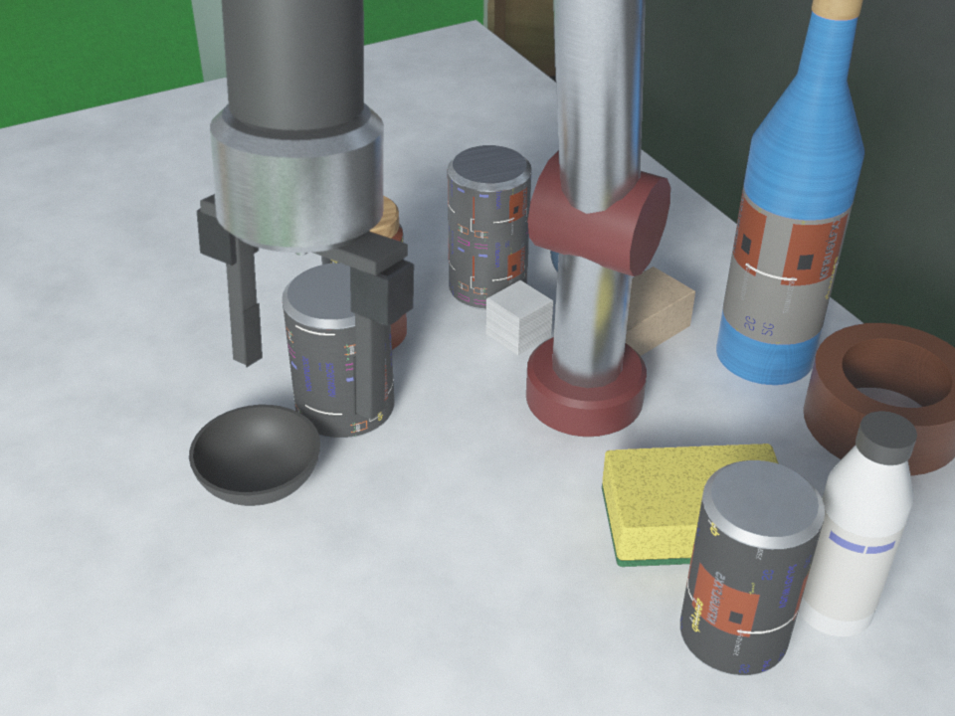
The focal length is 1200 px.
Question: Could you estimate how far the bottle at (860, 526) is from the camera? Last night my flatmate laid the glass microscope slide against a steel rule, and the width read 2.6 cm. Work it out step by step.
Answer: Actual size ≈ 4.4 cm
Endpoints: (825, 511), (900, 536)
Apparent size = √((900 - 825)² + (536 - 511)²) = 79 px
Depth = focal length · actual size / apparent size = 1200 · 4.4 / 79 = 66.8 cm
